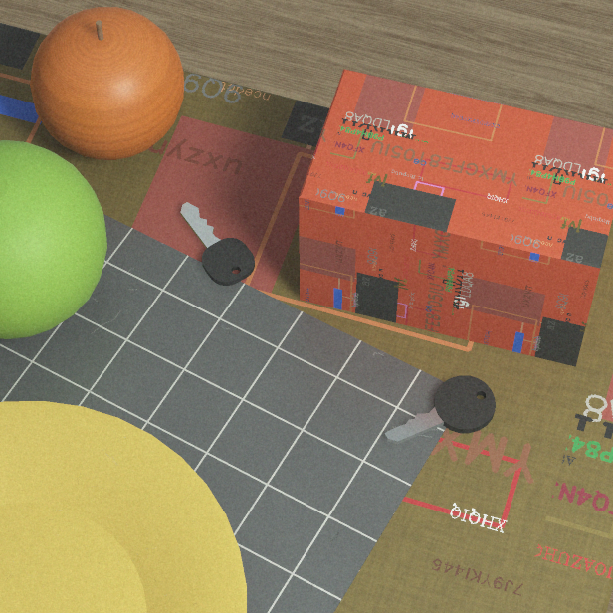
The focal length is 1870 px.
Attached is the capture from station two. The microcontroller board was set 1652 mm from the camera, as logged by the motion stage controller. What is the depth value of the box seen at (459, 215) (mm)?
724 mm.
